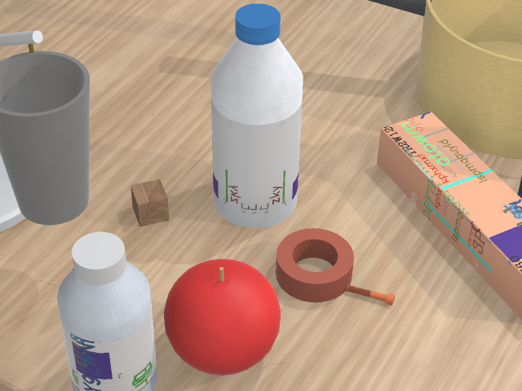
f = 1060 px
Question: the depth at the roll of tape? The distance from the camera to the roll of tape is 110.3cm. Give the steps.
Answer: Distance from the camera ~ 110.3 cm (given)
No estimate is needed, so the answer is 110.3 cm.
